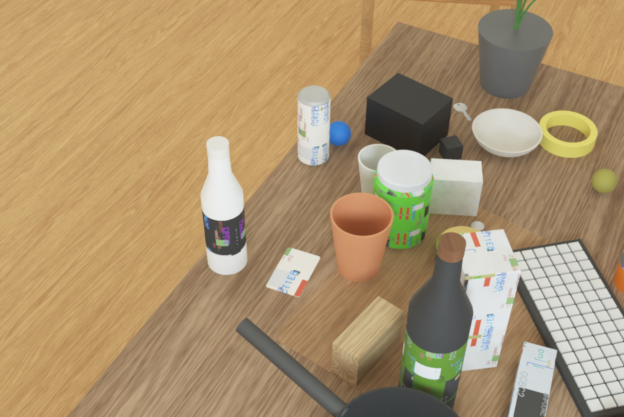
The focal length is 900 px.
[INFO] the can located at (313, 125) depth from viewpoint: 57 in.
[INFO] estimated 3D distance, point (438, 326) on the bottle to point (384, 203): 12.1 in.
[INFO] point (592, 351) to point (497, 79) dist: 23.1 in.
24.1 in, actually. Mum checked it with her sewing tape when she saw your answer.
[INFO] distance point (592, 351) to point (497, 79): 24.1 in.
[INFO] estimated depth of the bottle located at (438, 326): 42.2 in.
